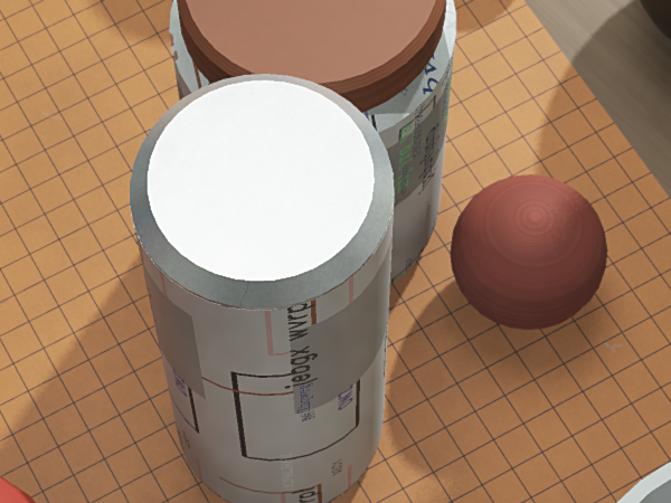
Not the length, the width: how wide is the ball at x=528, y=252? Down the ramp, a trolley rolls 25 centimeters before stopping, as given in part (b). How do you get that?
Depth ≈ 50.1 cm
Opposite edges: (473, 197), (583, 306)
Size in the image = sqrt((583 - 473)^2 + (306 - 197)^2) = 155 px
Focal length ≈ 1990 px
Actual size = depth * size in the image / focal length = 50.1 * 155 / 1990 = 3.9 cm
